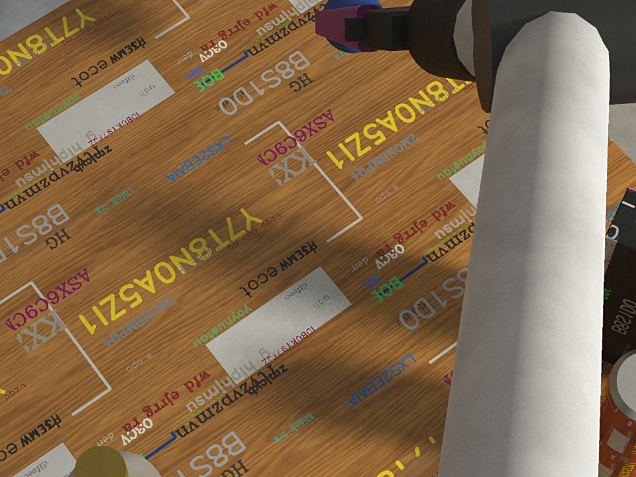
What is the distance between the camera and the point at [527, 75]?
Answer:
31.6in
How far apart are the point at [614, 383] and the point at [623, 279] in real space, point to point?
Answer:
2.9in
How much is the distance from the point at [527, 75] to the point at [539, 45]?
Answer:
1.2in
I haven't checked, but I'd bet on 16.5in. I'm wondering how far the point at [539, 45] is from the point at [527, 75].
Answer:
1.2in
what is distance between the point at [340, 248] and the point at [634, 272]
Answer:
10.2in
